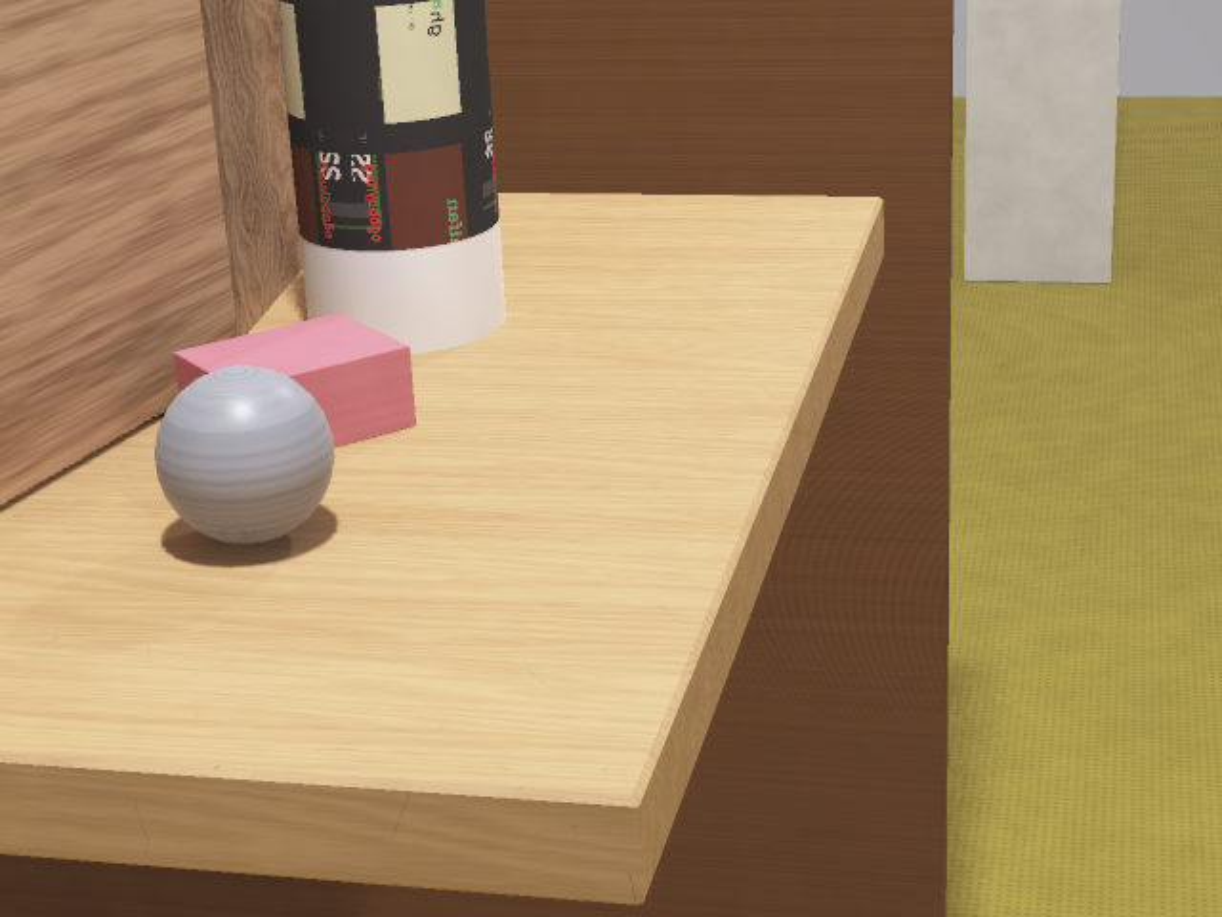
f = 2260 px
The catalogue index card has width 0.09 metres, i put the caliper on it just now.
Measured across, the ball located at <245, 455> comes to 0.05 metres.
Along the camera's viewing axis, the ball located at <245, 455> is 0.65 metres out.
